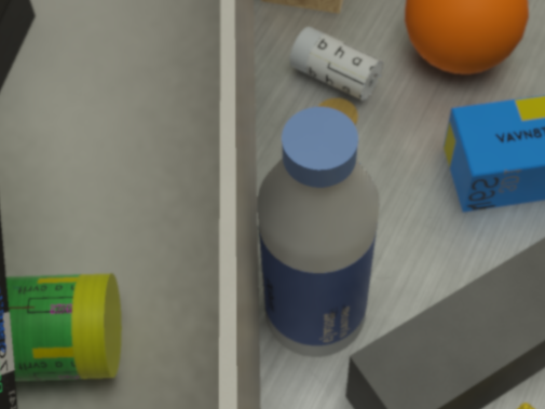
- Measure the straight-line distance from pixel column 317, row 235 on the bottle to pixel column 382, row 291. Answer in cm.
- 13cm
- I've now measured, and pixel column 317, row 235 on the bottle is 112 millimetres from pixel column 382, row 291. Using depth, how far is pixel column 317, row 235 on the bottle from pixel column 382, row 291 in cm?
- 11.2cm
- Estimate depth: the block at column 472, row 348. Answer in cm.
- 39.4cm
